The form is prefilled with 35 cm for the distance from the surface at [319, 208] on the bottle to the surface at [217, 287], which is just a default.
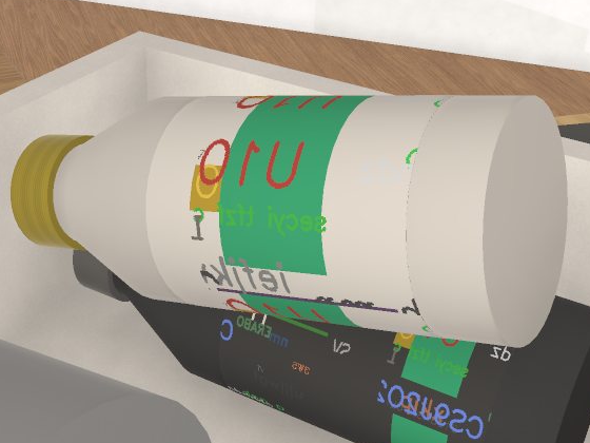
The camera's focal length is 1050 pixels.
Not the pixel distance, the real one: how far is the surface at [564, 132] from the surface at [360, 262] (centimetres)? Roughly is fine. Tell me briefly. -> Straight line: 27 cm.
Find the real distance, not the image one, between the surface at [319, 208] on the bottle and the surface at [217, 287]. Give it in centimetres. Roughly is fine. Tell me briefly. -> approx 4 cm
